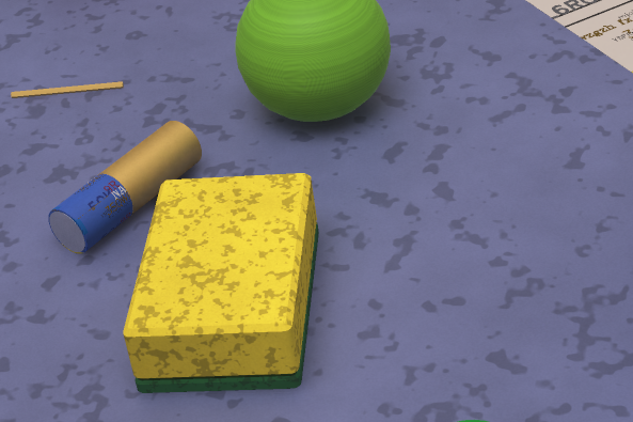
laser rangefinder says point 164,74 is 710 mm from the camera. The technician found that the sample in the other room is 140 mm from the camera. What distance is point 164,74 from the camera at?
710 mm
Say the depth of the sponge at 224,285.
535 mm
